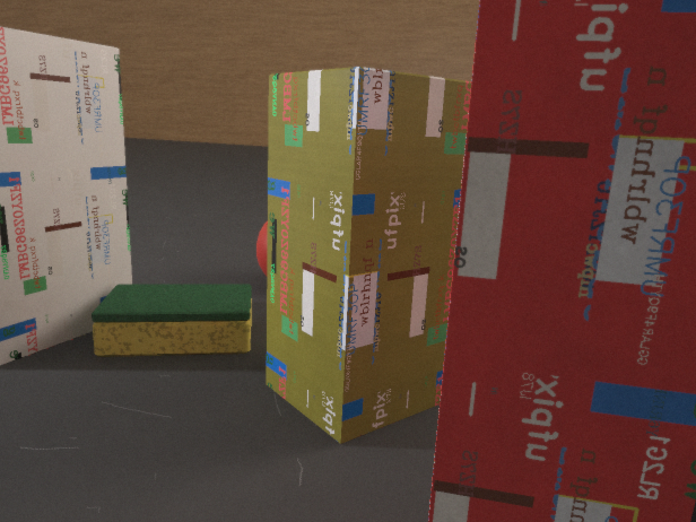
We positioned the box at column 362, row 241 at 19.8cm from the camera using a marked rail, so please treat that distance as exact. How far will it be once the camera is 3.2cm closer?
16.6cm

